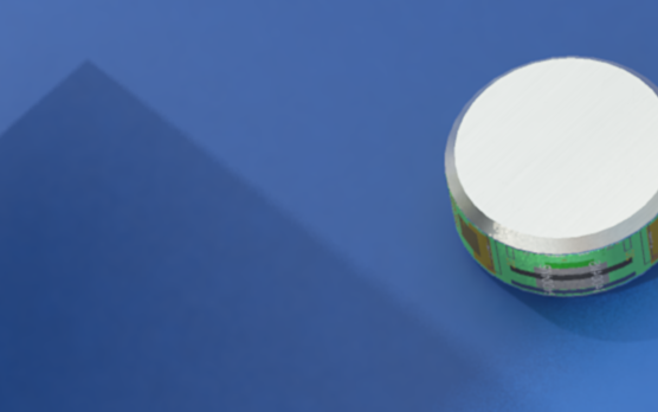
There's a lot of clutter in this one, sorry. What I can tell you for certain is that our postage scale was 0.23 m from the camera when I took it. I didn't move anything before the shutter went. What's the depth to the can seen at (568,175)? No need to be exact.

1.9 m

